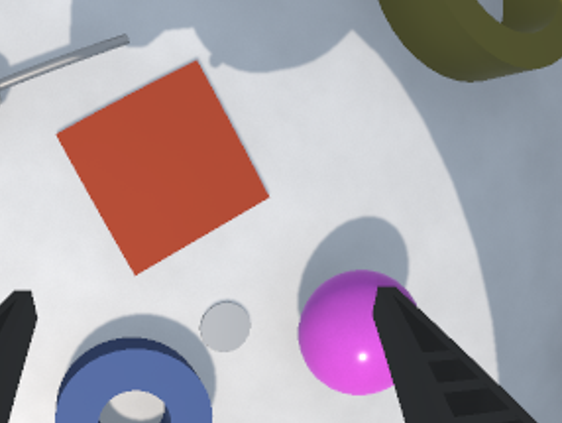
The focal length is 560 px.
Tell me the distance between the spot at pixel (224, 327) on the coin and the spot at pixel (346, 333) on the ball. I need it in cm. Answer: ~6.1 cm
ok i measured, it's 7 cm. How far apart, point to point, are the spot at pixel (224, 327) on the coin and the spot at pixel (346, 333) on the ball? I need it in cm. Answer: 7 cm
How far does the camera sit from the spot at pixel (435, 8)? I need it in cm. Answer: ~27.7 cm
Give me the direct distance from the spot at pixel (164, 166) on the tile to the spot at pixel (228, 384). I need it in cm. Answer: ~12.3 cm
